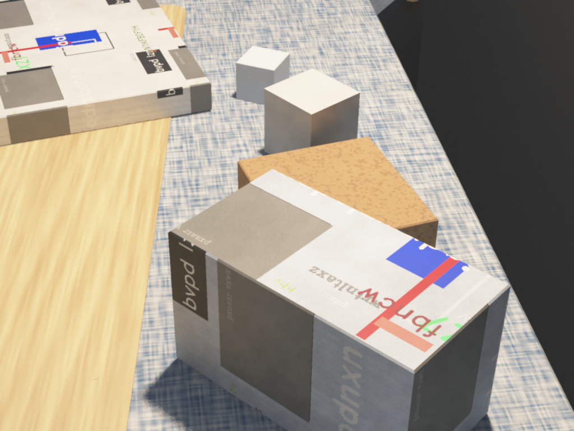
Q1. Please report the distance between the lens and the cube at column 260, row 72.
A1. 25.9 inches.

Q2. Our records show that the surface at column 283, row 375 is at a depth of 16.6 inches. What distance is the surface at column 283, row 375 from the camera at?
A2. 16.6 inches.

